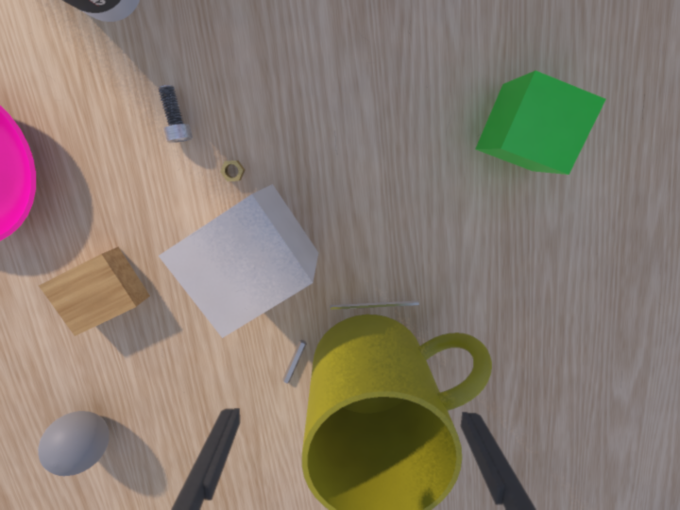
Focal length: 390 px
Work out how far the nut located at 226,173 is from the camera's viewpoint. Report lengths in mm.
253 millimetres
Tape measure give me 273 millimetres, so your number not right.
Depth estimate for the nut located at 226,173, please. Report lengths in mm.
273 millimetres
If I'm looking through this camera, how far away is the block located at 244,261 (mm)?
222 millimetres
